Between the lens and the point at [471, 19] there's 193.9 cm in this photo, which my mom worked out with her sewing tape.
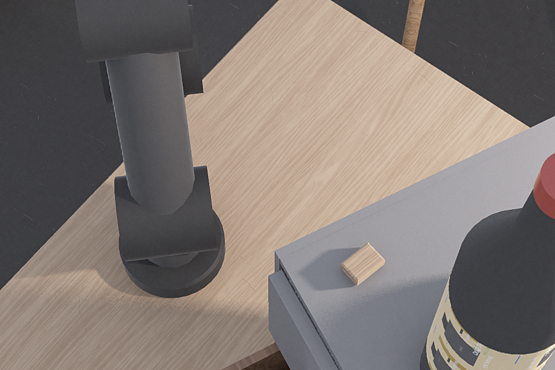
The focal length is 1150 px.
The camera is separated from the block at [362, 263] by 65.1 cm.
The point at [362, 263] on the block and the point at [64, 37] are 136.3 cm apart.
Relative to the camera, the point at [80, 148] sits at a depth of 182.5 cm.
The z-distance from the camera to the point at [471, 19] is 193.9 cm.
